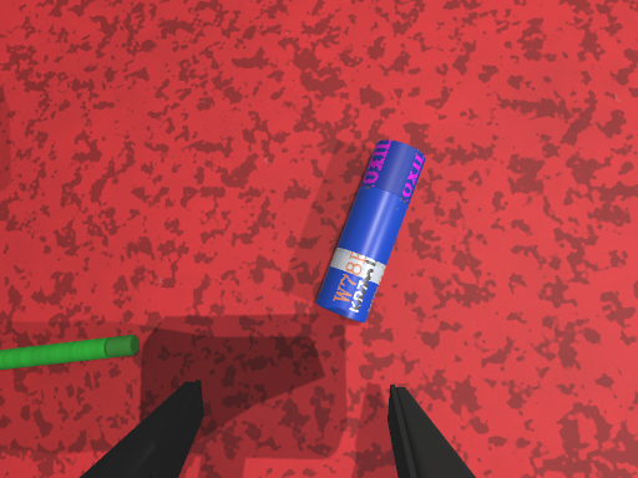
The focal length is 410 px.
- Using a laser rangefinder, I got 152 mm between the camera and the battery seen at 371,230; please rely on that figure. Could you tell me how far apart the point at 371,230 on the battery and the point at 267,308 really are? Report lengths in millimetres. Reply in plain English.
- It comes to 58 mm.
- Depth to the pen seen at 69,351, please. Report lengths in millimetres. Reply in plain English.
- It's 175 mm away.
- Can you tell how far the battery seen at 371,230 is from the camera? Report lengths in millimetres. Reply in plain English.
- According to the information above, 152 mm.
